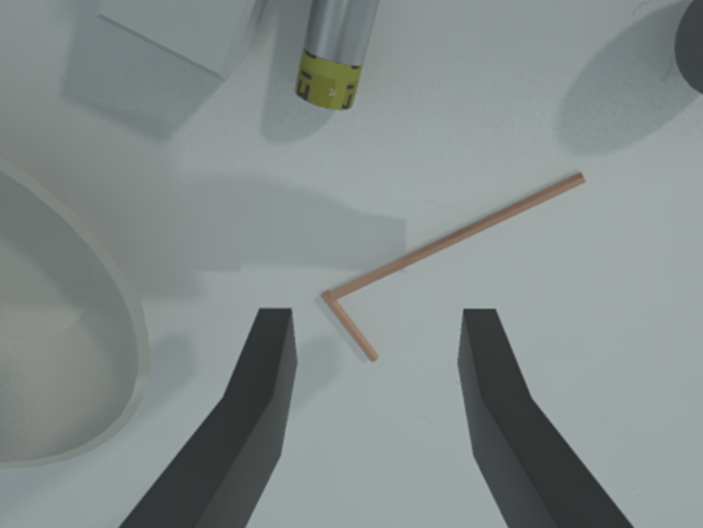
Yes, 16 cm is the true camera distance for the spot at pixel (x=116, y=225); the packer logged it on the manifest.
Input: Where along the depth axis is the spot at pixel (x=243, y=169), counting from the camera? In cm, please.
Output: The camera is 14.9 centimeters from the spot at pixel (x=243, y=169).
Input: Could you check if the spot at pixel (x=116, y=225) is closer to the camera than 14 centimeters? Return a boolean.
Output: False
